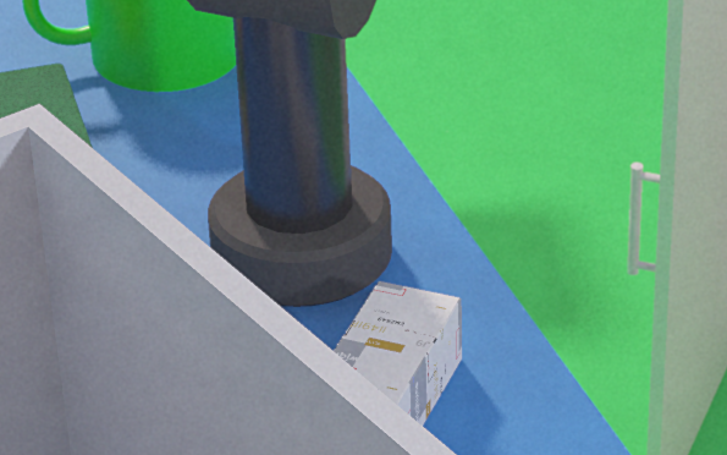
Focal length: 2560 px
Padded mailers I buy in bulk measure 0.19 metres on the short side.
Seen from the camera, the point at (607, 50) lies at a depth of 3.34 metres.
